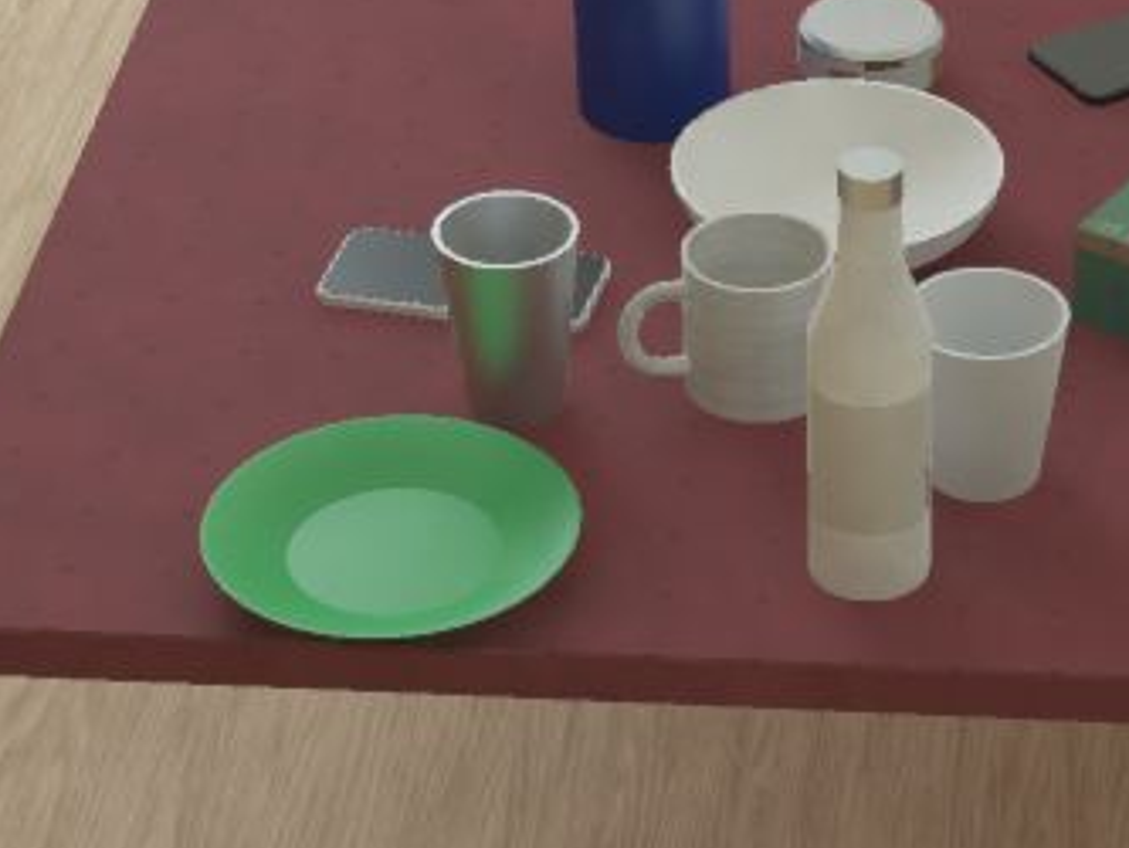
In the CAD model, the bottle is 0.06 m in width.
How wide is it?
0.06 m
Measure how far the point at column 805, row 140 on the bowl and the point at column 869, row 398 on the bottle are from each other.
0.44 m
